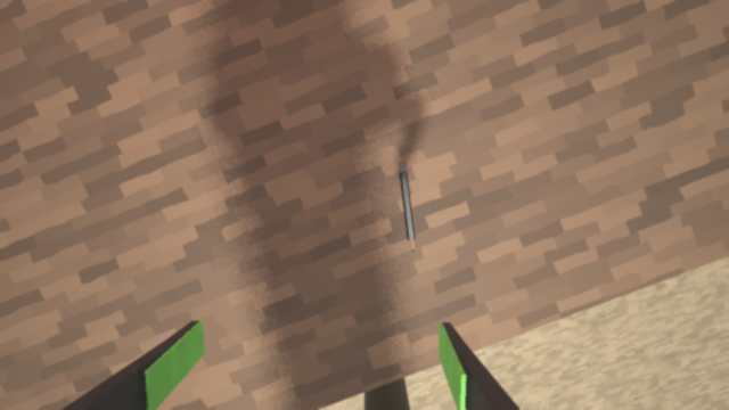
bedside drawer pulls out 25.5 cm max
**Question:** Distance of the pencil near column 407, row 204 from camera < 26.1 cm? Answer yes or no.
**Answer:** No

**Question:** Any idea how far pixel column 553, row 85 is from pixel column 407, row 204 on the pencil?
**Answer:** 19.8 cm

